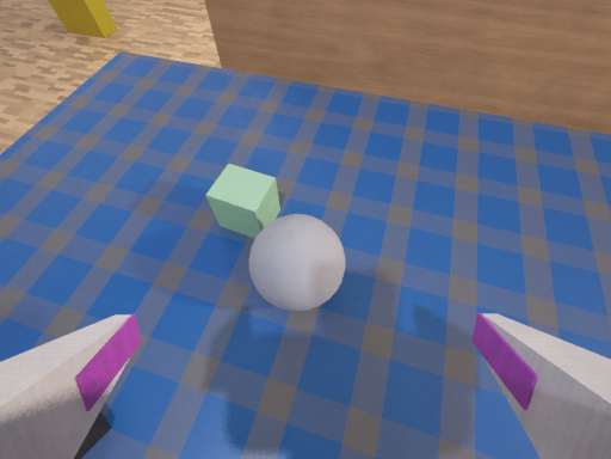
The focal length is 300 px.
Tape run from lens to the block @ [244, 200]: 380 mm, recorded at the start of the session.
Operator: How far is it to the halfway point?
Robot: 190 mm
